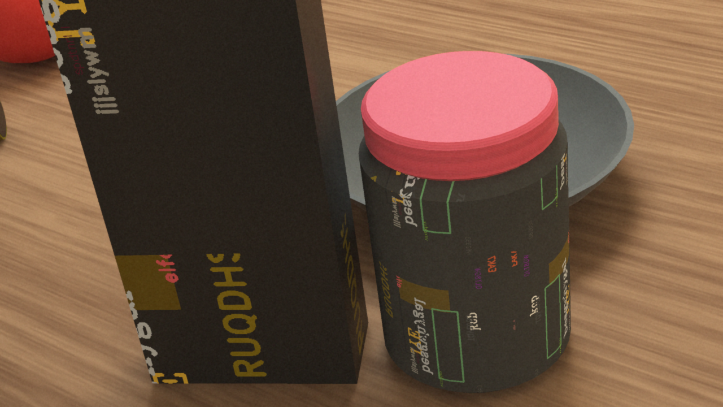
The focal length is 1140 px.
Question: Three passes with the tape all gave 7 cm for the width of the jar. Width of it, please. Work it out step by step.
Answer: Real size ≈ 7.0 cm (as stated)
So the width is 7.0 cm.
